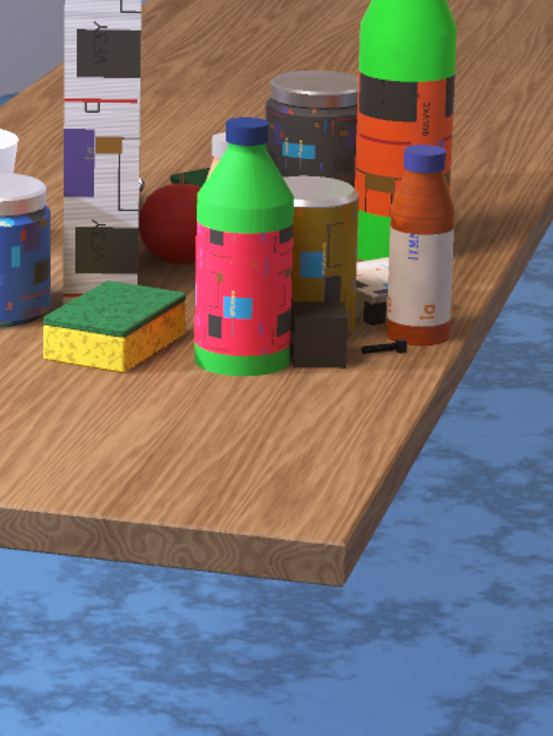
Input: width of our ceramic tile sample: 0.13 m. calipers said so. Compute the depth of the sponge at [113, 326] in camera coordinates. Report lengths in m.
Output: 2.17 m
